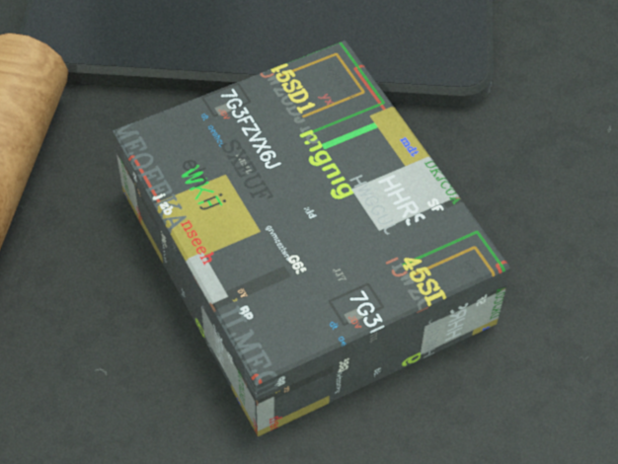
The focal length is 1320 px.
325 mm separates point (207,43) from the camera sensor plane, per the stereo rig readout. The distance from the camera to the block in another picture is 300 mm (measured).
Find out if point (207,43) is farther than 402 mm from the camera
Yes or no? no
